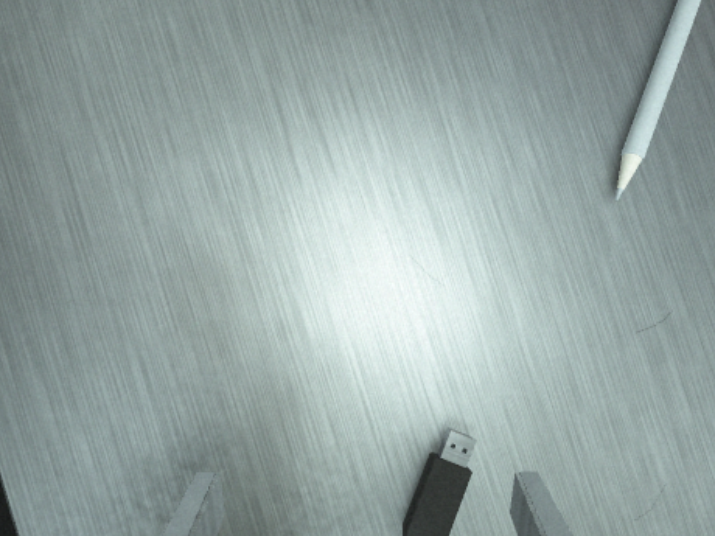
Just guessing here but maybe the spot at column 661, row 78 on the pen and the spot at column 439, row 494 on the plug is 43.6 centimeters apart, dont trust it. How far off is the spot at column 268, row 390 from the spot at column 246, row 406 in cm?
Approximately 1 centimeter.
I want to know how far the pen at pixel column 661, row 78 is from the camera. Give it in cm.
Approximately 20.5 centimeters.
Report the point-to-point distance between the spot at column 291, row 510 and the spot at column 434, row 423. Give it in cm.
Approximately 6.6 centimeters.
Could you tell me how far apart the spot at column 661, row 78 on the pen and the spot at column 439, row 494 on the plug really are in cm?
Approximately 20.8 centimeters.
